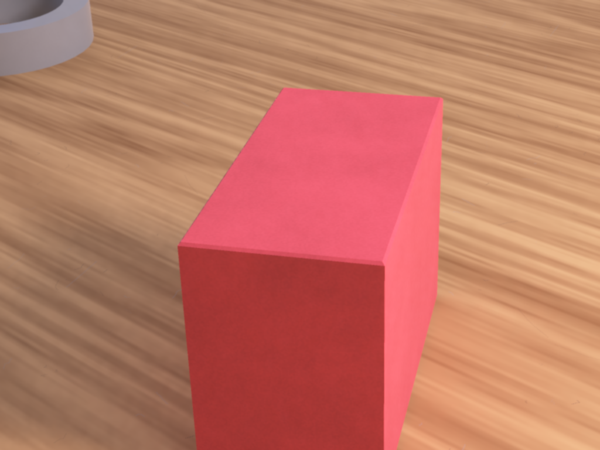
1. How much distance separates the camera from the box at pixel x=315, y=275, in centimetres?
It's 29.7 cm away.
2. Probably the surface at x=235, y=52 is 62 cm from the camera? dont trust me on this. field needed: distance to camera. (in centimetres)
Around 65.1 cm.
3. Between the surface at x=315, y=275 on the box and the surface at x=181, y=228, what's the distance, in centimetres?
18.3 cm or so.
